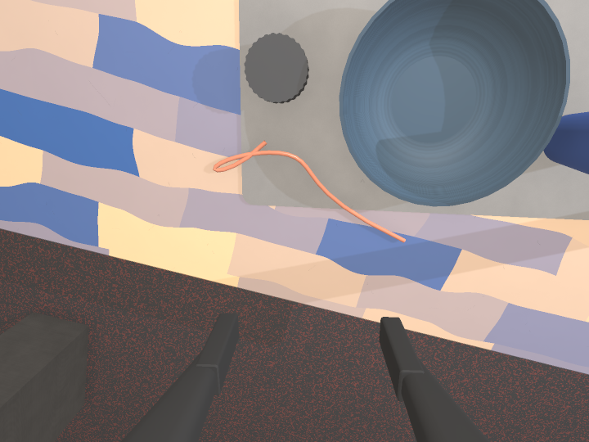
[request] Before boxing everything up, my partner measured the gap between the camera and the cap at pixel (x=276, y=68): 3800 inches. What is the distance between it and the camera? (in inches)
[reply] It looks closer to 12 inches, so I'd double-check that 3800 inches.
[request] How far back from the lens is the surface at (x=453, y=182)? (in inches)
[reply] 12.8 inches
